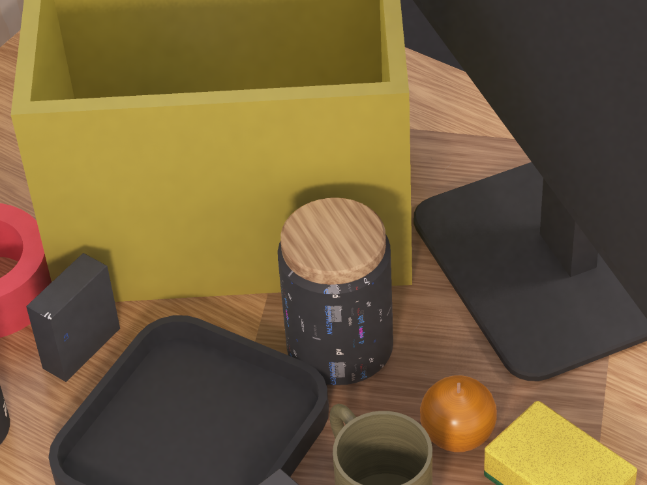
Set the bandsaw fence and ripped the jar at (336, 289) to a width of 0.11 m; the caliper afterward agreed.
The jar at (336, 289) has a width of 0.11 m.
